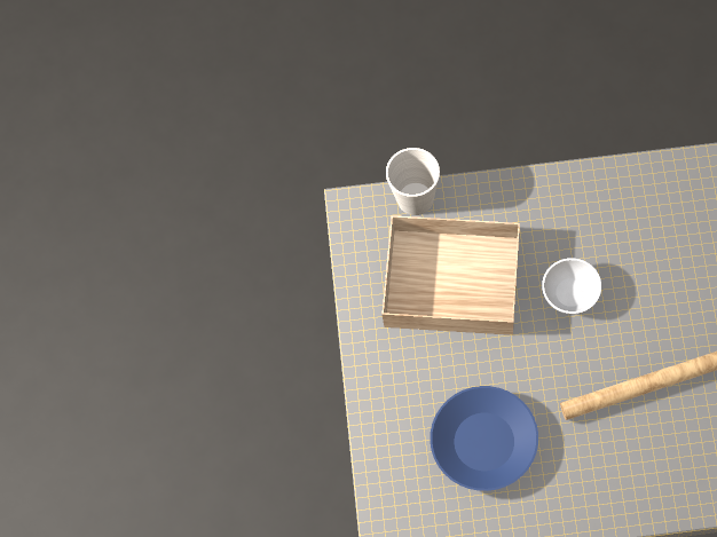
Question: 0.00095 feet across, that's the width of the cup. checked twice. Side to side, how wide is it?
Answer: That 0.00095 feet doesn't fit this picture. I'd estimate 0.2 feet.

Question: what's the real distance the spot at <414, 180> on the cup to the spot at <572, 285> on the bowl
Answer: 0.9 feet

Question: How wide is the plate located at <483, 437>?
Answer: 0.5 feet

